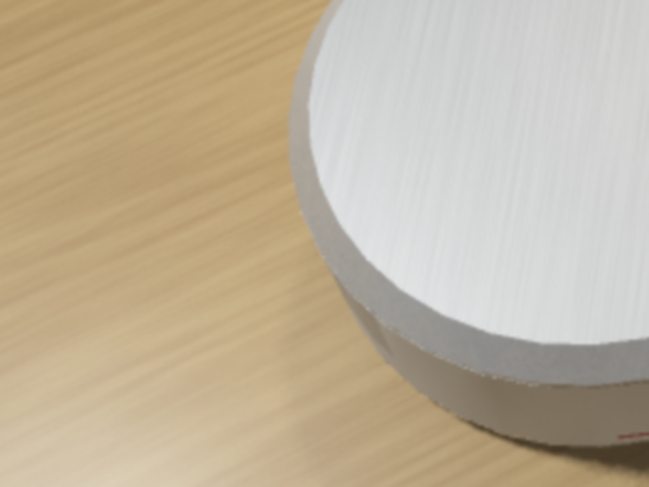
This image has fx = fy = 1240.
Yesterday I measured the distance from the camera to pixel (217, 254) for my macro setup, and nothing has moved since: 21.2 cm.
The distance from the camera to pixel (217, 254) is 21.2 cm.
